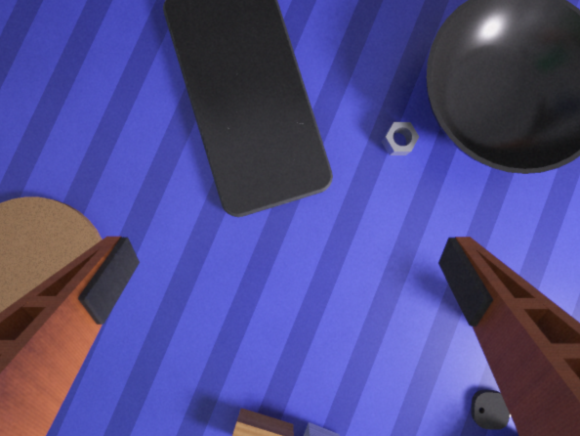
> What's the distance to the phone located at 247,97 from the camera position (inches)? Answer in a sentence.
It's about 7.8 inches away.
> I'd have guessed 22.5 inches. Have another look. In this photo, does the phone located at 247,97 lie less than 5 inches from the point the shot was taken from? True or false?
False.
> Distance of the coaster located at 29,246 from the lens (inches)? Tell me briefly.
About 7.7 inches from the camera.
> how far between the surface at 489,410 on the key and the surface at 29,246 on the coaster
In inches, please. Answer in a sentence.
I'd say 12.5 inches.
